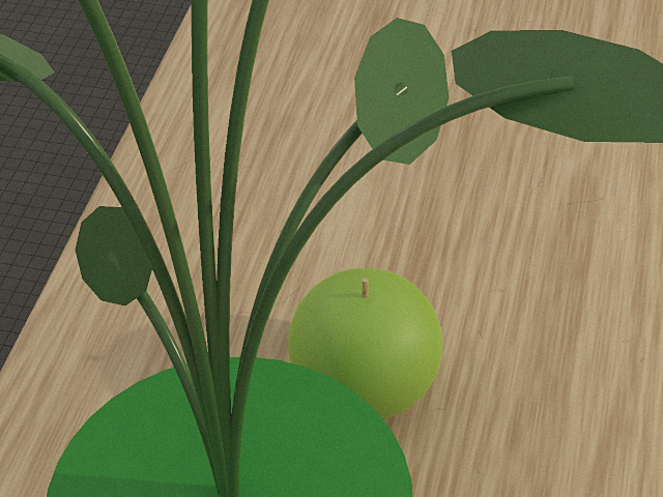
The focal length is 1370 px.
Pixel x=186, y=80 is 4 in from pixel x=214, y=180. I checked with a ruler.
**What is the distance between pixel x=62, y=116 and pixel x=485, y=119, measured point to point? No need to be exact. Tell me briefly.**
I get 20 in.

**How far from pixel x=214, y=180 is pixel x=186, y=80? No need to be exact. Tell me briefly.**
That's given as 4 in.

